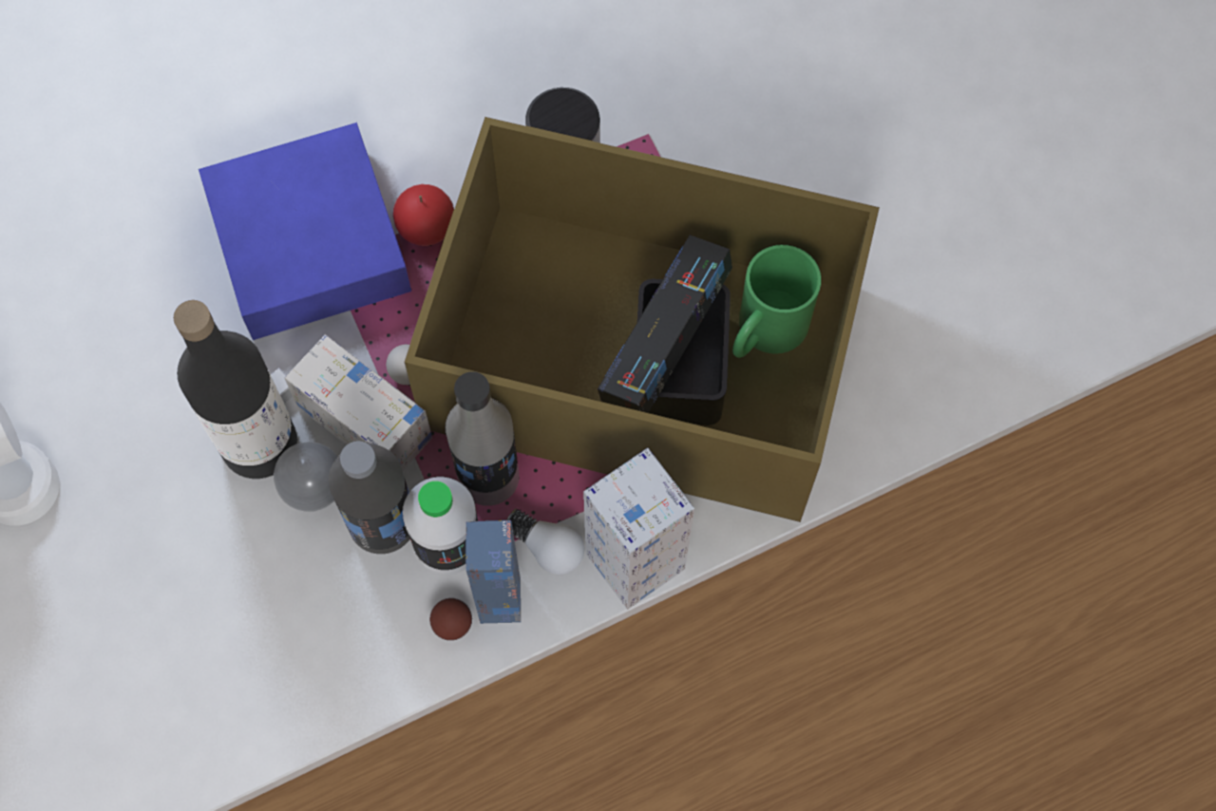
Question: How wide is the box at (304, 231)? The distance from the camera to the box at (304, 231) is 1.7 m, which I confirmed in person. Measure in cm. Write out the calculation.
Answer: Depth = 170.0 cm (your figure)
Opposite edges: (223, 255), (384, 205)
Apparent size = √((384 - 223)² + (255 - 205)²) = 169 px
Focal length ≈ 1750 px
Physical size = depth × apparent size / focal length = 170.0 × 169 / 1750 = 16.4 cm
